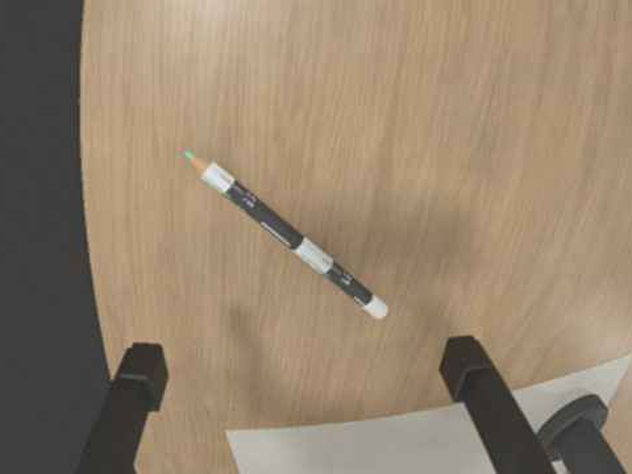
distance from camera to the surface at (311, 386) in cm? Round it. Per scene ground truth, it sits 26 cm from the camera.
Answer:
It's 26 cm away.
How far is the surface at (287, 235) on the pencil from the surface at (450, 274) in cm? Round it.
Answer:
11 cm
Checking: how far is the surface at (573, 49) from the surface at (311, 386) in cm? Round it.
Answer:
It comes to 27 cm.
